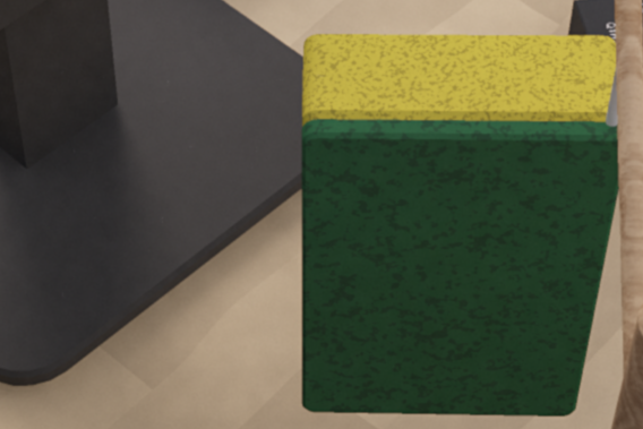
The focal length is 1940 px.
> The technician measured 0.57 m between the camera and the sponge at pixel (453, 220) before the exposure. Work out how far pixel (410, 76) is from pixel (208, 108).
0.525 m
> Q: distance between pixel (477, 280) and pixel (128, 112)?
0.509 m
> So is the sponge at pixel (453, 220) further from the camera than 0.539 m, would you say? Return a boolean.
true
